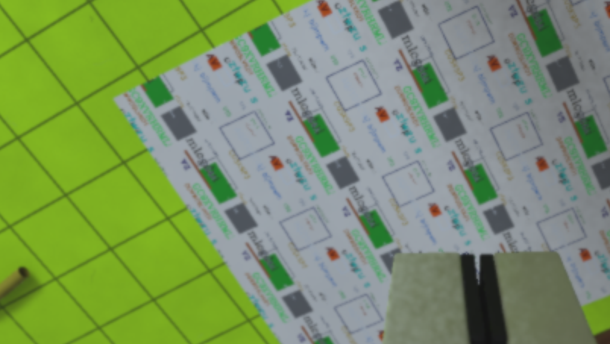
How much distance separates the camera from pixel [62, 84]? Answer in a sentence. The distance between the lens and pixel [62, 84] is 41.5 centimetres.
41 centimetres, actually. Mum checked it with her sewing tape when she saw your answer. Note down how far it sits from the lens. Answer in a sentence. The camera is separated from pixel [62, 84] by 41 centimetres.
